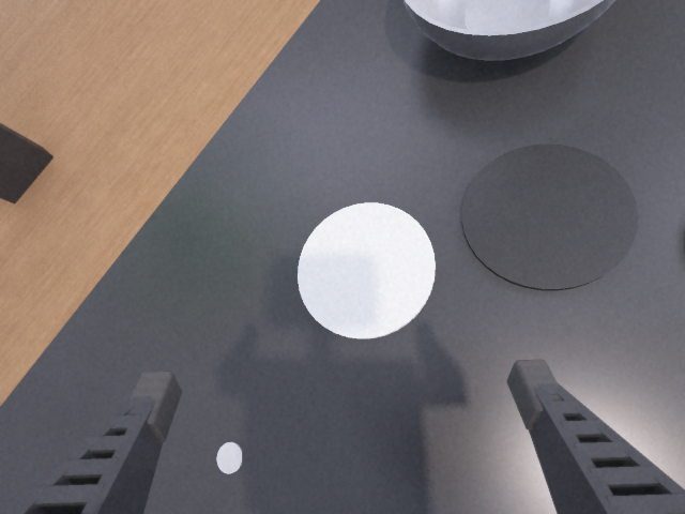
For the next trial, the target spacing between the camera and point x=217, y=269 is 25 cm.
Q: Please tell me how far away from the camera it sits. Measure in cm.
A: Somewhere near 29.1 cm.
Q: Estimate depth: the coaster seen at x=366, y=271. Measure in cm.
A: Estimated at 25.2 cm.
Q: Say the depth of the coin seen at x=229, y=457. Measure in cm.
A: Its depth is about 24.2 cm.
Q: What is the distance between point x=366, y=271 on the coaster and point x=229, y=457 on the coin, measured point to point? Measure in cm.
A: Somewhere around 14.8 cm.
